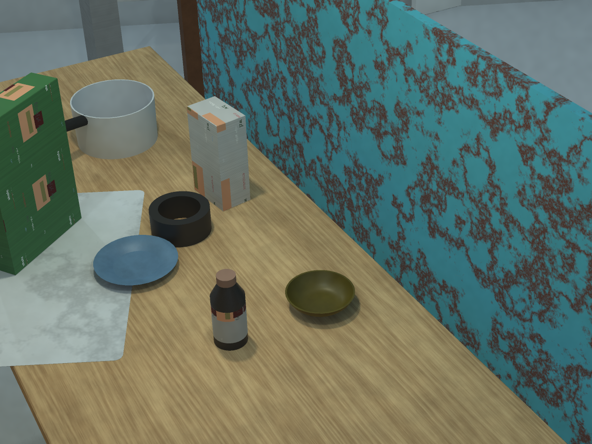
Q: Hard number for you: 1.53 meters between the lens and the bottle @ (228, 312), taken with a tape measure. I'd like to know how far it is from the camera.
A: 1.53 meters
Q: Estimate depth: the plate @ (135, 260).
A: around 1.77 meters
